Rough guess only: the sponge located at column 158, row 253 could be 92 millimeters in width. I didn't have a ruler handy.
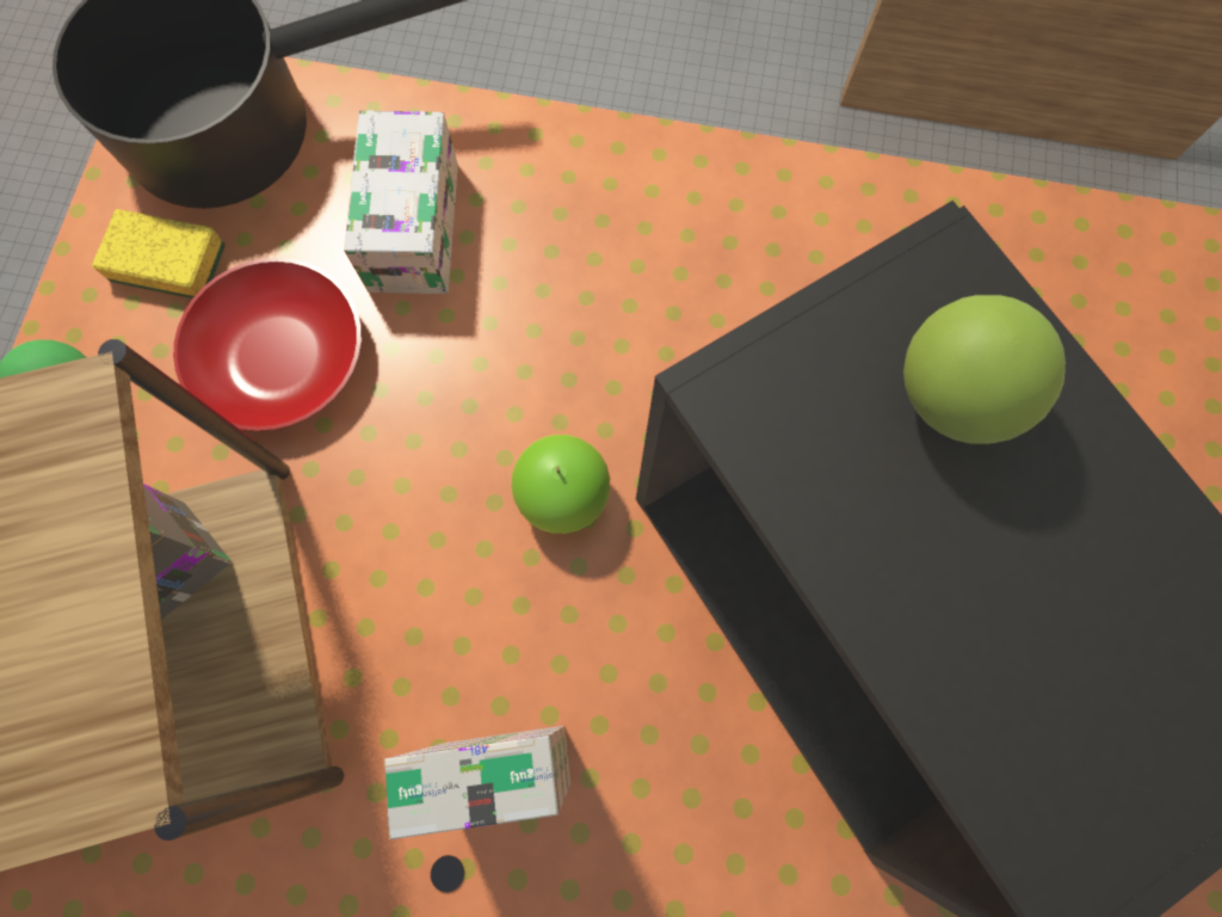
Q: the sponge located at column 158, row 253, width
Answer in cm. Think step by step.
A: Depth ≈ 70.7 cm
Opposite edges: (151, 289), (165, 218)
Size in the image = √((165 - 151)² + (289 - 218)²) = 72 px
Focal length ≈ 860 px
Actual size = depth · size in the image / focal length = 70.7 · 72 / 860 = 5.9 cm
